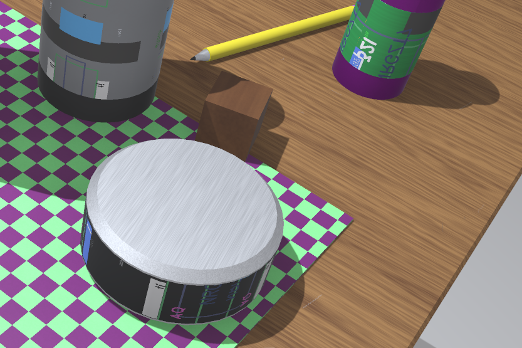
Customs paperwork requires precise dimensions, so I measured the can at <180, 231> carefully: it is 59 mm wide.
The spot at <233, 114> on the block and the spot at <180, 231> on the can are 70 mm apart.
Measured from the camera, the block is 305 mm away.
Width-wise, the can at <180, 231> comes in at 59 mm.
